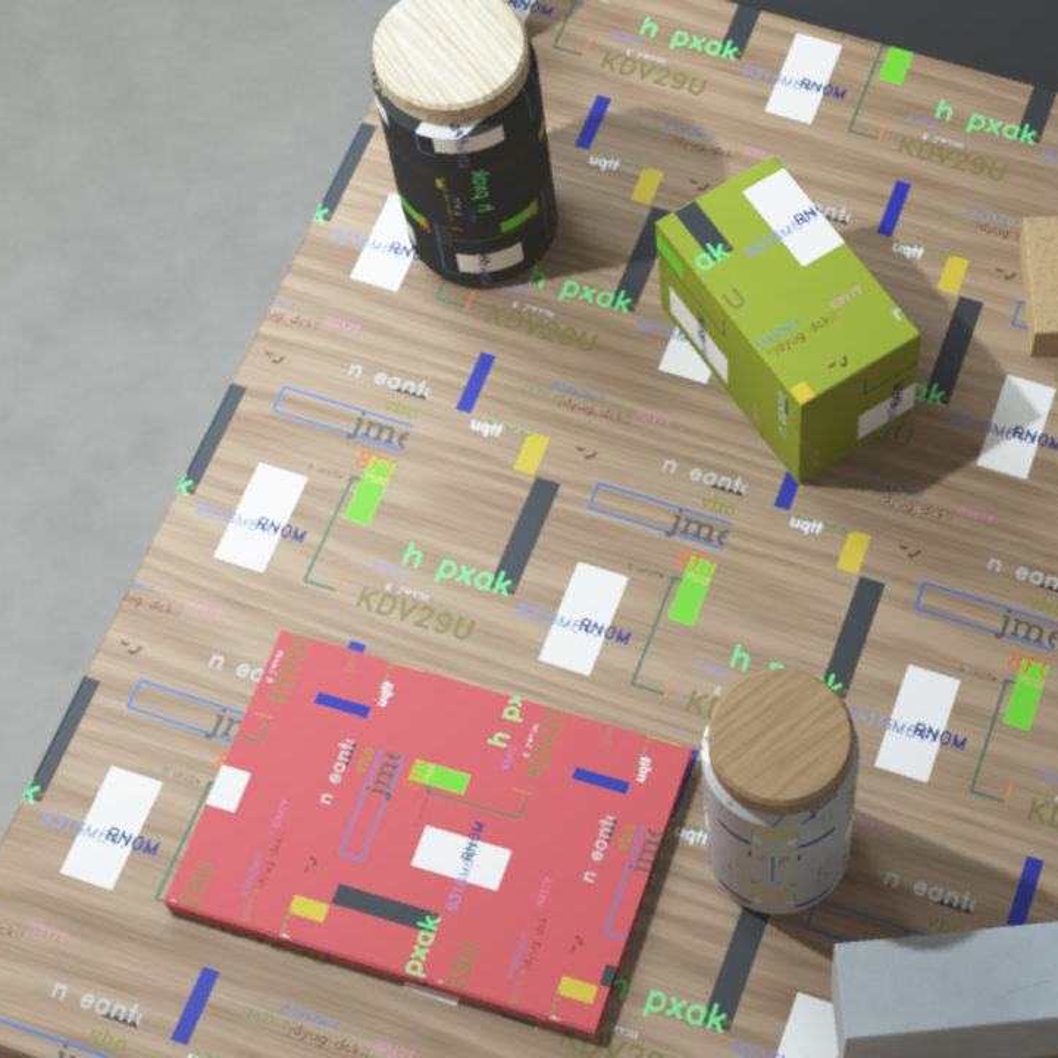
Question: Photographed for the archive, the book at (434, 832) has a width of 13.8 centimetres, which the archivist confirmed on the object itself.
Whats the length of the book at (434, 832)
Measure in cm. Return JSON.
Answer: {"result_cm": 20.1}

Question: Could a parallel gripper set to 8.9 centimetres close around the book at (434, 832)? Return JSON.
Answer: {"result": false}

